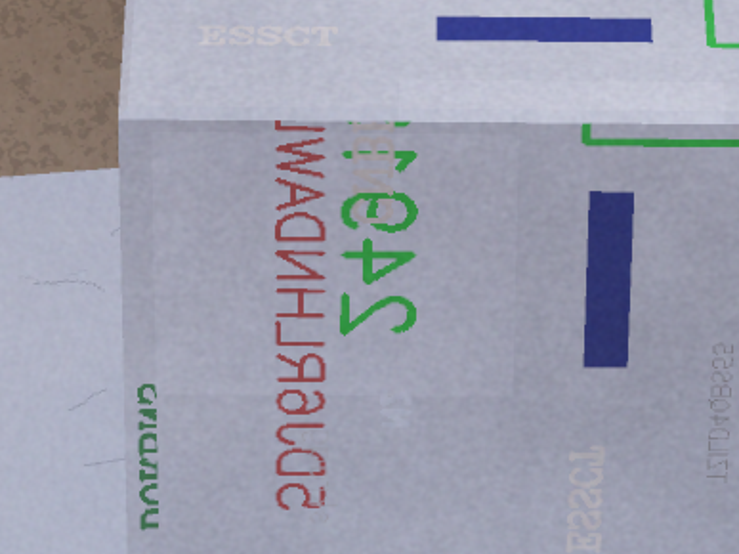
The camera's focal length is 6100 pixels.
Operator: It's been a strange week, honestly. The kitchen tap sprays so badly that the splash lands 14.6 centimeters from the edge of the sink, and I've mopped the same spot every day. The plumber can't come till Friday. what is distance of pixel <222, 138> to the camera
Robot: 50.4 centimeters
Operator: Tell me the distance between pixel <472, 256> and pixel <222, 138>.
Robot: 2.4 centimeters
